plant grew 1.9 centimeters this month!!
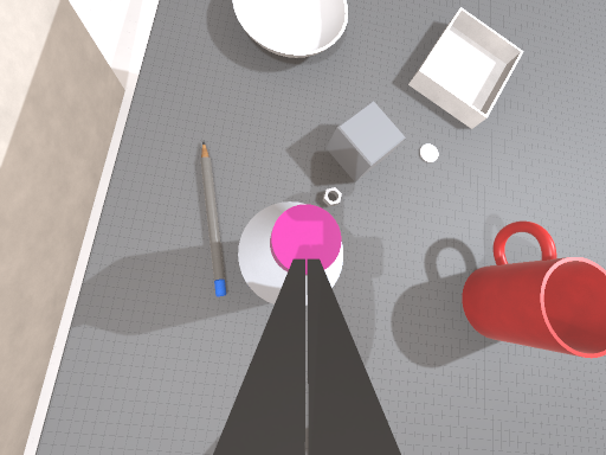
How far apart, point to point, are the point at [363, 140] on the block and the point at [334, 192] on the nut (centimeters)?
5.8
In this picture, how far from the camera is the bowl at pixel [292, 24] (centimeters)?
34.6
